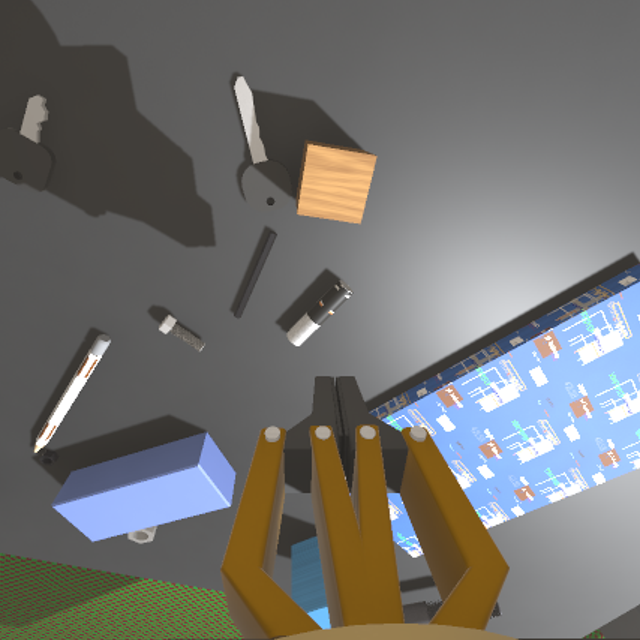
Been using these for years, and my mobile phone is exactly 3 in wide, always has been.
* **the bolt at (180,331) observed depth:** 7 in
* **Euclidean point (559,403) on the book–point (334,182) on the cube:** 8 in
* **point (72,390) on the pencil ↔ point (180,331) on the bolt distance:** 3 in
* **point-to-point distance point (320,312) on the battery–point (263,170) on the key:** 3 in
